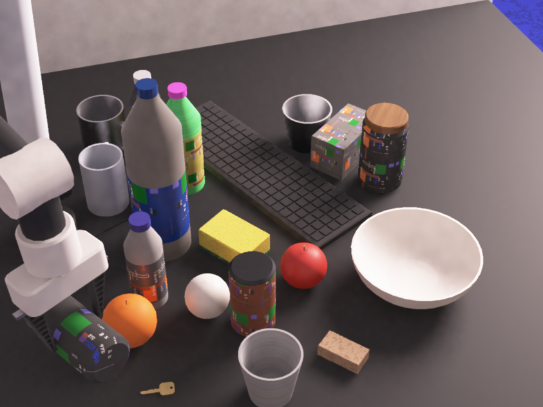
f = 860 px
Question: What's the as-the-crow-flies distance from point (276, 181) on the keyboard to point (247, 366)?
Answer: 16.5 inches or so.

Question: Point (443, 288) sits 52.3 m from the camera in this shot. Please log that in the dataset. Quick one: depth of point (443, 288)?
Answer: Roughly 52.3 inches. The 52.3 m figure must have the wrong number or unit.

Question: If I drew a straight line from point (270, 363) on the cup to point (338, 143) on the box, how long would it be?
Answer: Around 17.9 inches, point to point.

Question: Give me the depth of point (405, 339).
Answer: It's 49.8 inches away.

